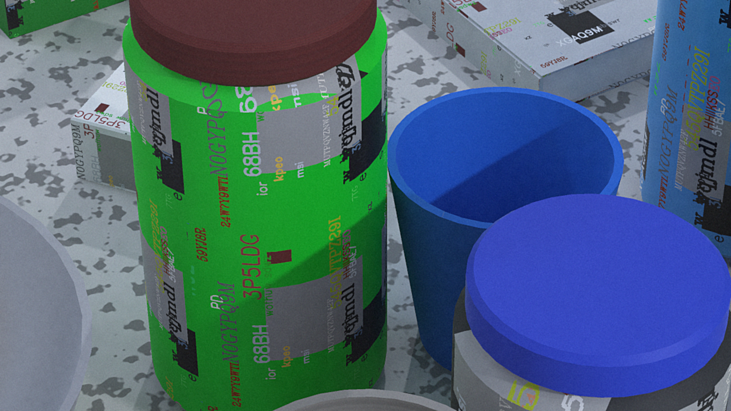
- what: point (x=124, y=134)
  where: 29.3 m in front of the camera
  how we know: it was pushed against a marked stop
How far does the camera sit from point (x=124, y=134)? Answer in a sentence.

Roughly 29.3 inches. The 29.3 m figure must have the wrong number or unit.

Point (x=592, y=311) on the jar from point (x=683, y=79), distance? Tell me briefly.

Estimated: 6.6 inches.

